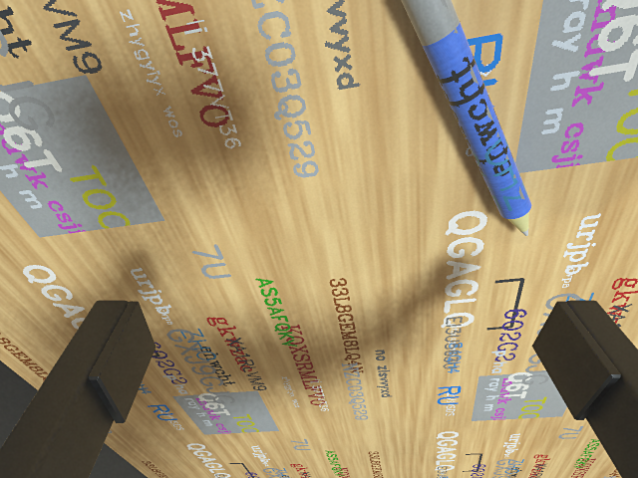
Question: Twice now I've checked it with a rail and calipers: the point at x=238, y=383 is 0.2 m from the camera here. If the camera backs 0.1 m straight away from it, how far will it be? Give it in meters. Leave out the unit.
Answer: 0.3

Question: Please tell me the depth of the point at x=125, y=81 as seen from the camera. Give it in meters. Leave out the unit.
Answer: 0.101

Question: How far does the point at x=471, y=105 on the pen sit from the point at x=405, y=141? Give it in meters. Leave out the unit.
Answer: 0.021

